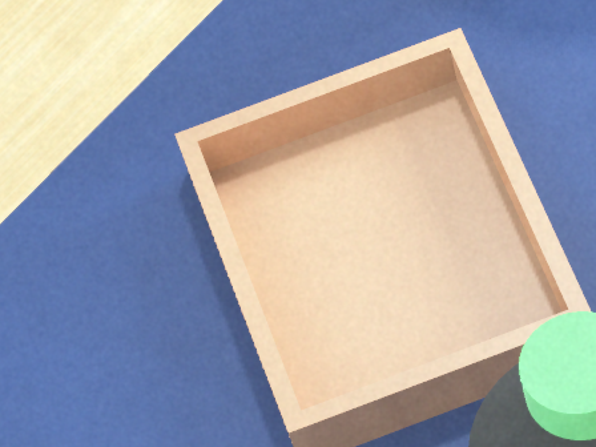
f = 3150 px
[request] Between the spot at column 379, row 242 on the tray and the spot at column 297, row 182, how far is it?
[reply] about 3.7 centimeters
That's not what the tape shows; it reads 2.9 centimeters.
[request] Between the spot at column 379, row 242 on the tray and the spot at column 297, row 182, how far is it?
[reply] 2.9 centimeters
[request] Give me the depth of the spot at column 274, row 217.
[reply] about 77.9 centimeters
